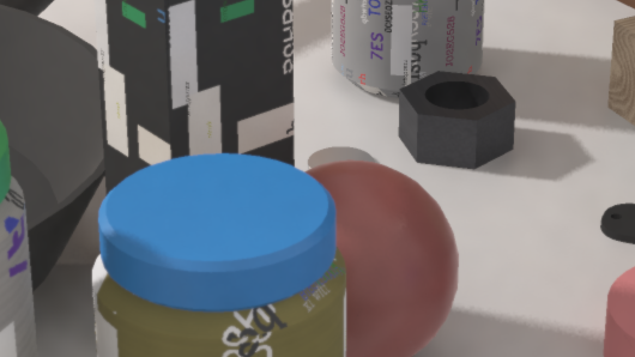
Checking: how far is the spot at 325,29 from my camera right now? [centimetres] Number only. 89.1
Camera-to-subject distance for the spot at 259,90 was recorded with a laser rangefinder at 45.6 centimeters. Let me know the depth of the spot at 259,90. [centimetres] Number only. 45.6
